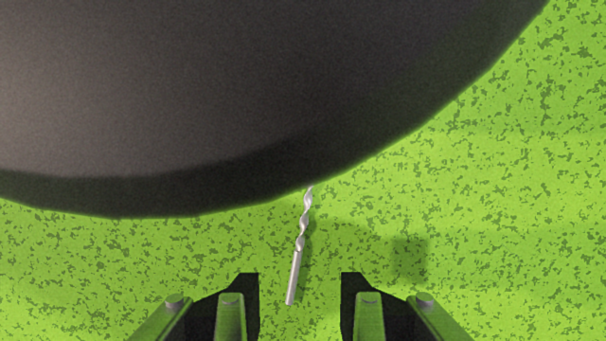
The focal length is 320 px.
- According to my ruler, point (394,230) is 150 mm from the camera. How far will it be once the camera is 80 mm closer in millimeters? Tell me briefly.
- Going by the figure you gave, it's 70 mm.
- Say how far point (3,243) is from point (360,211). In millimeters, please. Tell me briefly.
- 177 mm
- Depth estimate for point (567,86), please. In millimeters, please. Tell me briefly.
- Depth: 136 mm.
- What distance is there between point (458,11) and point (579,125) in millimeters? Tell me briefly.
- 167 mm
